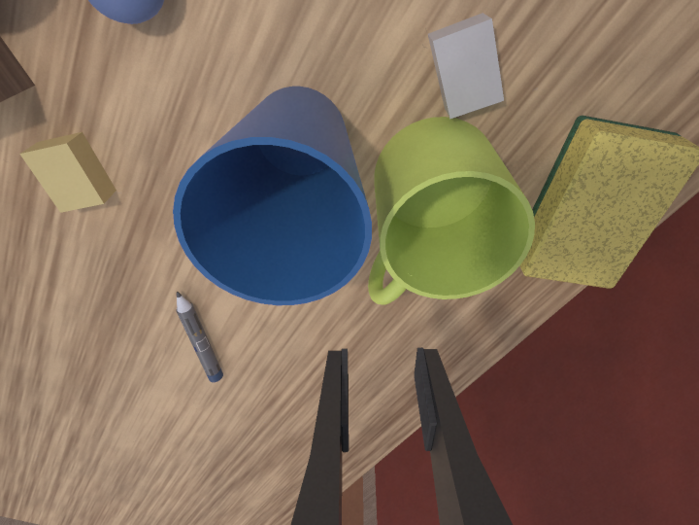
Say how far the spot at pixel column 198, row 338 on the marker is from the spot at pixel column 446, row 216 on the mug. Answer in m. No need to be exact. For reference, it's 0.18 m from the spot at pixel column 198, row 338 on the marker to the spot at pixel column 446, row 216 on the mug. 0.18
